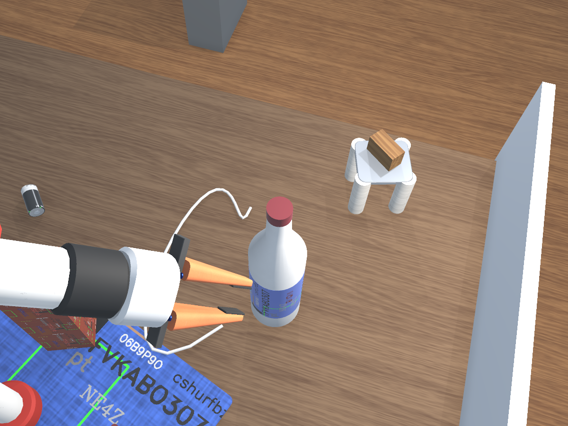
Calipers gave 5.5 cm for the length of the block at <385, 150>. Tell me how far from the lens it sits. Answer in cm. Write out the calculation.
True size = 5.5 cm (from the question)
Edges: (371, 135), (399, 164)
Apparent size = sqrt((399 - 371)**2 + (164 - 135)**2) = 40 px
Focal length ~ 580 px
Distance = focal length * true size / apparent size = 580 * 5.5 / 40 = 79.8 cm
